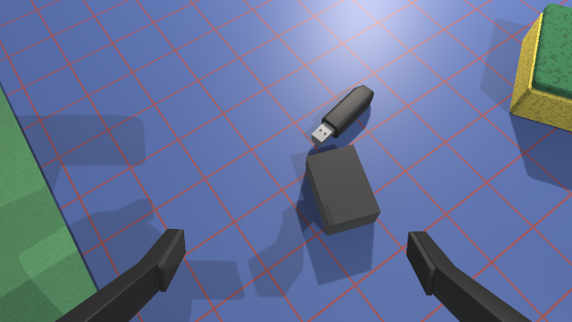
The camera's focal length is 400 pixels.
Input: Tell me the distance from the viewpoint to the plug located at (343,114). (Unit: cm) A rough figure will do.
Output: 24 centimeters
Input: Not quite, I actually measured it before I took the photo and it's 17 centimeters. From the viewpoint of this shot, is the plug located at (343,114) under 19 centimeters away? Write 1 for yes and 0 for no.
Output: 1
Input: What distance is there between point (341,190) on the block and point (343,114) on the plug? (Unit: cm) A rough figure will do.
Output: 4 centimeters
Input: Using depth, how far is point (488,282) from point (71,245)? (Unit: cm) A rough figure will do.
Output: 85 centimeters
